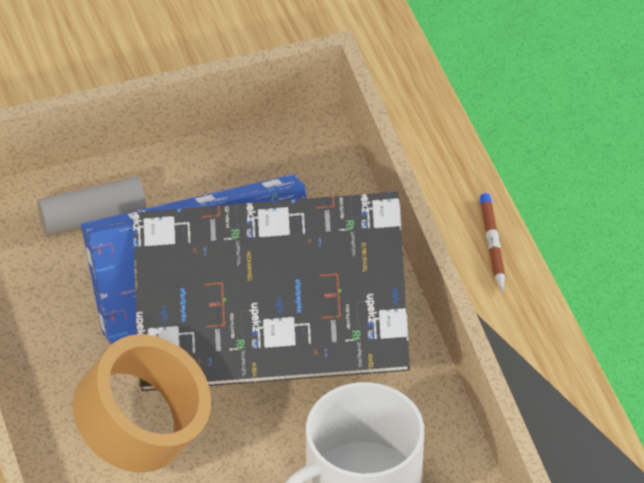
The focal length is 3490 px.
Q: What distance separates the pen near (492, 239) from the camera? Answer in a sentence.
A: The camera is separated from the pen near (492, 239) by 2.93 meters.
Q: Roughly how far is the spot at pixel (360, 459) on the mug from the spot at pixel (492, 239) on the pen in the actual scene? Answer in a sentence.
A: The 3D distance between the spot at pixel (360, 459) on the mug and the spot at pixel (492, 239) on the pen comes to 0.25 meters.
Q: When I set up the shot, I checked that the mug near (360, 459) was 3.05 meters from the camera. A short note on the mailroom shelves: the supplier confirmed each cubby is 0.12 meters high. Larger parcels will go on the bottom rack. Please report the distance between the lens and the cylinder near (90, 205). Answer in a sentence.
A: The camera sees the cylinder near (90, 205) at a depth of 3.2 meters.
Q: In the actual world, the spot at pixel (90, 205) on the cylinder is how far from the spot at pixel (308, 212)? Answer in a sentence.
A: The straight-line distance between the spot at pixel (90, 205) on the cylinder and the spot at pixel (308, 212) is 0.24 meters.
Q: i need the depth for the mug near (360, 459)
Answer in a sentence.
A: The distance from the camera to the mug near (360, 459) is 3.05 meters.
